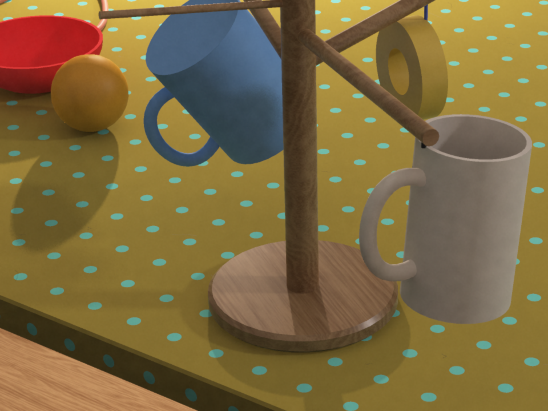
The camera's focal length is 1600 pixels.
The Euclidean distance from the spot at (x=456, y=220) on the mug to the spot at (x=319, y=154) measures 45.4cm.
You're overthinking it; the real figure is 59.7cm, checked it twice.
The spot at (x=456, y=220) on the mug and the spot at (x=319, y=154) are 59.7cm apart.
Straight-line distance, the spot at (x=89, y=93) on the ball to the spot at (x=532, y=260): 53.4cm.
